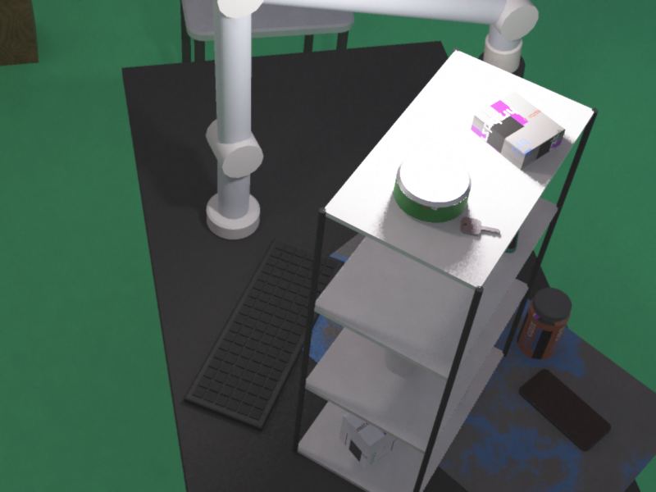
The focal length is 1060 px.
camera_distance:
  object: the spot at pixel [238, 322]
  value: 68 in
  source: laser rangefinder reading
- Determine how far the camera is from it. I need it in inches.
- 68 in
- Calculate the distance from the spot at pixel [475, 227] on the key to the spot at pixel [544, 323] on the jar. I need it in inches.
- 21.1 in
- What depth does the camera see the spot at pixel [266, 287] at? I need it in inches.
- 70 in
